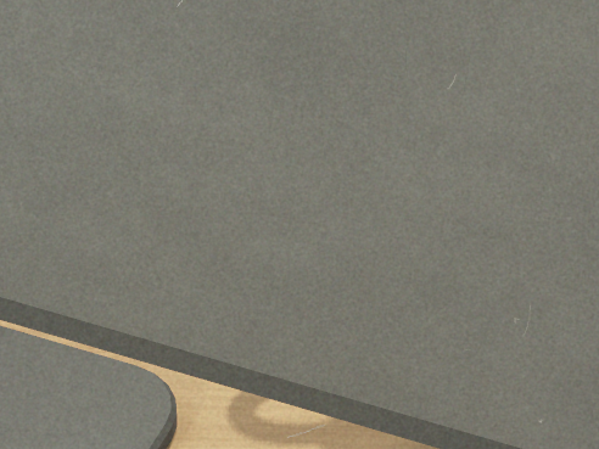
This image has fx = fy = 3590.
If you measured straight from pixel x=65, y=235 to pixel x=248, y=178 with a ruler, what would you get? 79 millimetres
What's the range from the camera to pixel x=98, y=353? 1331 millimetres
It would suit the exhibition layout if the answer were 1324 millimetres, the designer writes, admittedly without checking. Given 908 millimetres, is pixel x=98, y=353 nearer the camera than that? No
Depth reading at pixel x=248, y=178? 1106 millimetres
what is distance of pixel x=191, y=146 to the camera 1107 millimetres
